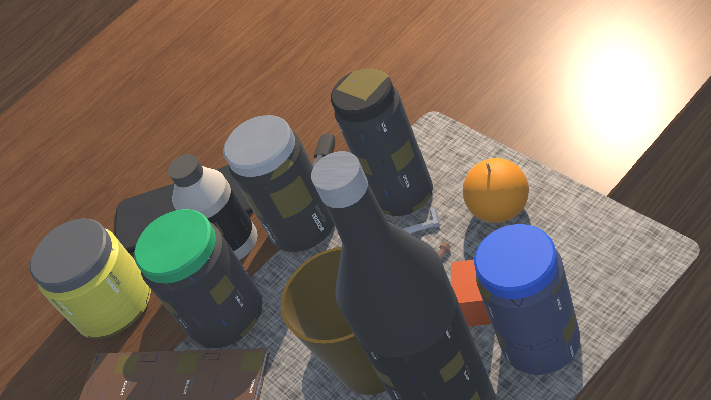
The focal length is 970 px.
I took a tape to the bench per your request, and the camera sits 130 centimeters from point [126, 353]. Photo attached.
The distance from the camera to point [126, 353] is 130 centimeters.
